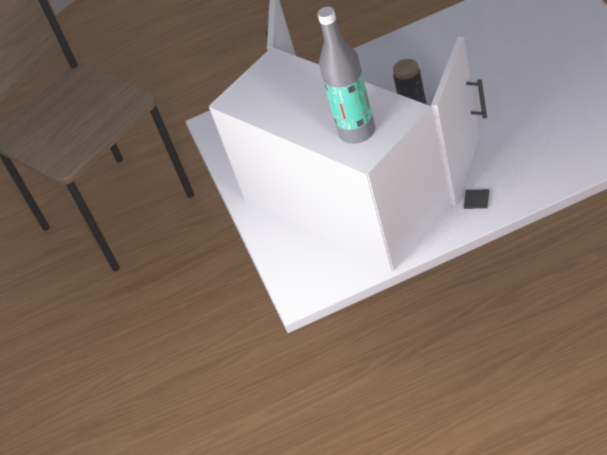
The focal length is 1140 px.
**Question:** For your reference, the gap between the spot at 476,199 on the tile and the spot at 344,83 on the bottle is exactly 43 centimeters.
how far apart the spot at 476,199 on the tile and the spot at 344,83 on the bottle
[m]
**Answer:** 0.43

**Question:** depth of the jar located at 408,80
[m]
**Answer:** 2.27

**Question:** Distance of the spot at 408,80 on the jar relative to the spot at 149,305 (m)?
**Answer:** 1.23

